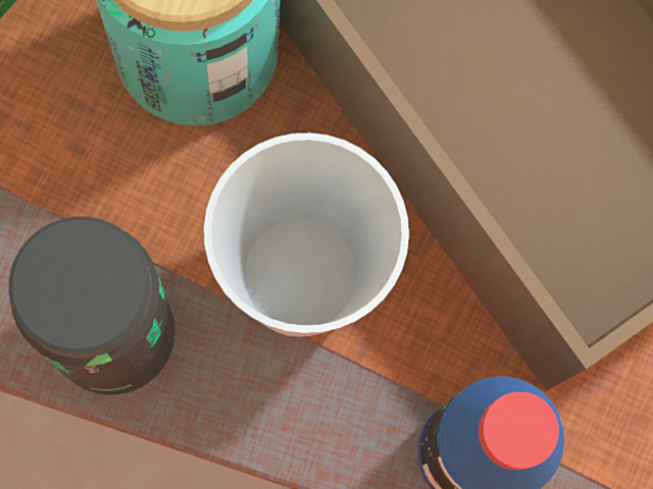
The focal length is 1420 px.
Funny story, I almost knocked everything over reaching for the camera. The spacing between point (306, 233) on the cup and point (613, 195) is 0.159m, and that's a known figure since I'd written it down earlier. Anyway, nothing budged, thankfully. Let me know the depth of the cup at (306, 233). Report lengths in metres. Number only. 0.713
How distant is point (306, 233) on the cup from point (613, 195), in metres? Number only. 0.159
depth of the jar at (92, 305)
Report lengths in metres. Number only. 0.567
